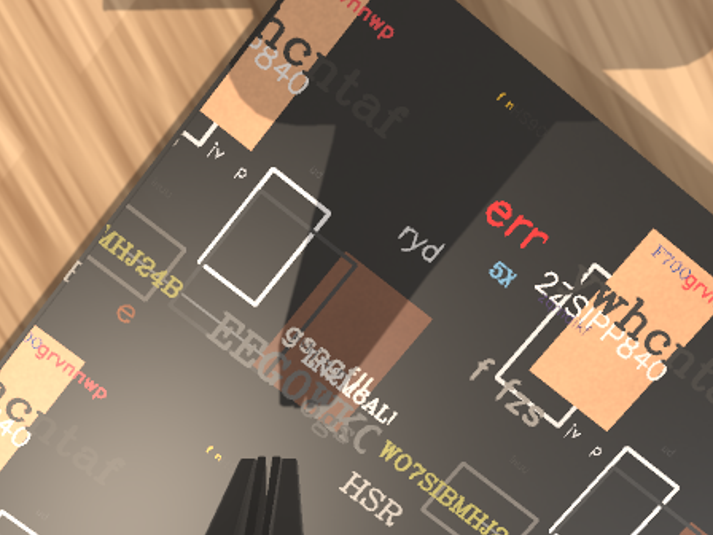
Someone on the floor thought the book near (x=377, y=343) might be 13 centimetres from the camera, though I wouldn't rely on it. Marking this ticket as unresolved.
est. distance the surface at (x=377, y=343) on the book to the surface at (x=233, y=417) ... 3 centimetres
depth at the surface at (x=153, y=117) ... 17 centimetres
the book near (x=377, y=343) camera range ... 17 centimetres
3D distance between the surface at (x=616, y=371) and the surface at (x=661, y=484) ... 2 centimetres
